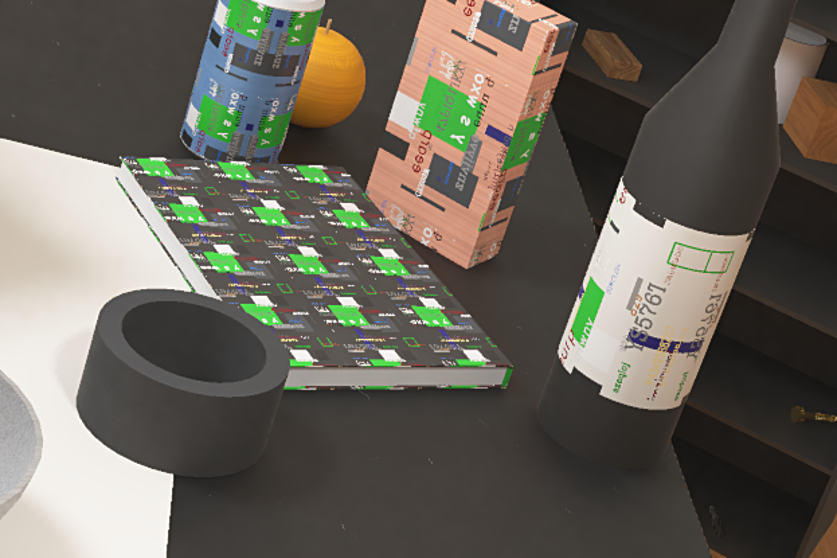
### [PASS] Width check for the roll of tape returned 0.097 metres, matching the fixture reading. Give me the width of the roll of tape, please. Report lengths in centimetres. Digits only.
9.7

